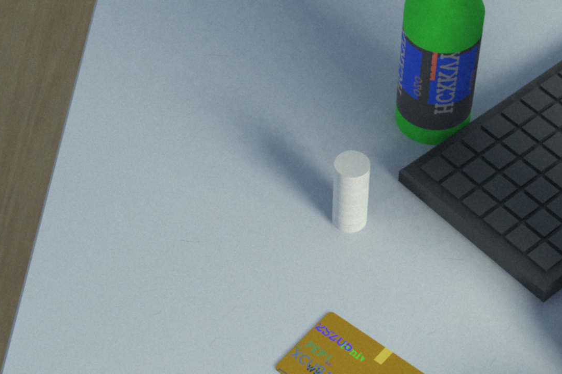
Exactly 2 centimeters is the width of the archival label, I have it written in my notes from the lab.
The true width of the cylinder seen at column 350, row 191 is 2 centimeters.
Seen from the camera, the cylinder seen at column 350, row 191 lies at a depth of 88 centimeters.
